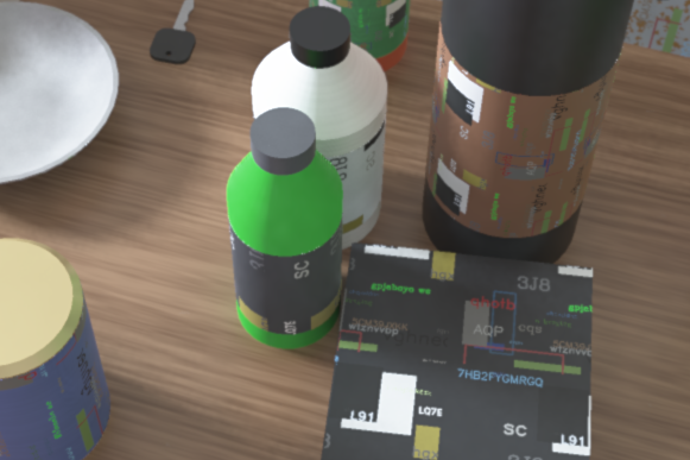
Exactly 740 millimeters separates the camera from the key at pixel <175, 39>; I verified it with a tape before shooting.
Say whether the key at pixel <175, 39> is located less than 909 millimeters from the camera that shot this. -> Yep.
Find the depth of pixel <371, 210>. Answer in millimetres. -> Around 659 millimeters.
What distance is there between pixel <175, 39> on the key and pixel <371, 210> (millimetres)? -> Around 161 millimeters.
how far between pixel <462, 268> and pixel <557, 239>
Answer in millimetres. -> Around 50 millimeters.
